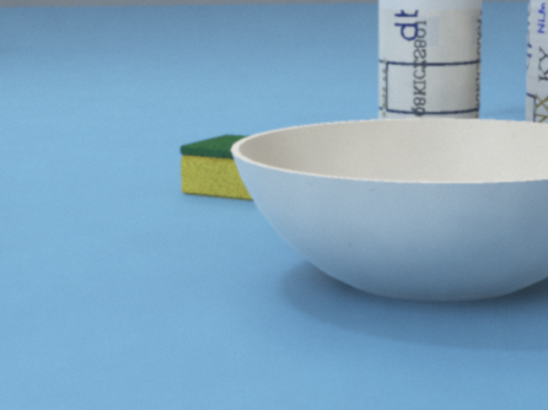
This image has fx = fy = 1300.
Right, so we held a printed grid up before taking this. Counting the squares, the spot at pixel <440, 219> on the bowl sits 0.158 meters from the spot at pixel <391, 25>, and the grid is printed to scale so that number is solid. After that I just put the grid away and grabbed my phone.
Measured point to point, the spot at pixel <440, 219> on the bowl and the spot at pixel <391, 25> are 0.158 meters apart.
